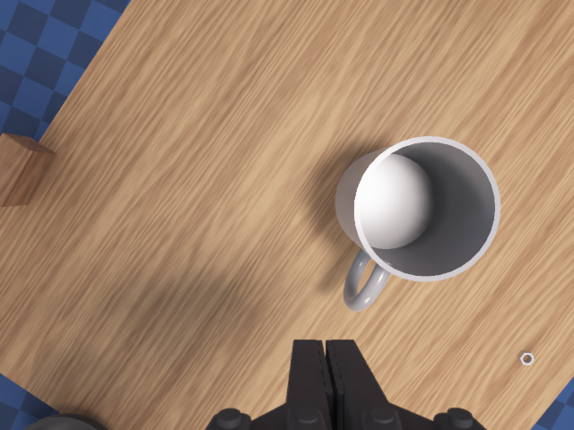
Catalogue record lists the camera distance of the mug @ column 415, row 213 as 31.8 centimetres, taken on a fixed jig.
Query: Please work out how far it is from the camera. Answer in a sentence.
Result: The z-distance from the camera to the mug @ column 415, row 213 is 31.8 centimetres.
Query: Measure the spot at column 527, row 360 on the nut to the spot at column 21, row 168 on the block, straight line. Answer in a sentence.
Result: Going straight from the spot at column 527, row 360 on the nut to the spot at column 21, row 168 on the block covers 41.6 centimetres.
